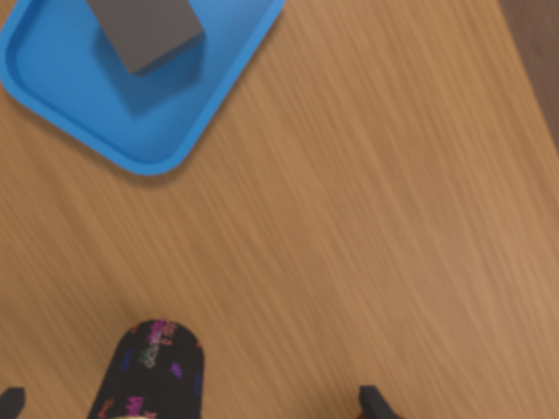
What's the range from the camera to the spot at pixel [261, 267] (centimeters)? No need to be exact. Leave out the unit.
37
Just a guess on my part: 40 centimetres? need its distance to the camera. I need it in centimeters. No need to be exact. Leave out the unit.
37
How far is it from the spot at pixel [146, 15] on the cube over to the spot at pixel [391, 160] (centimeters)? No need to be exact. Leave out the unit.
19
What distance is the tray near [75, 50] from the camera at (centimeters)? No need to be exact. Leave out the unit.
32
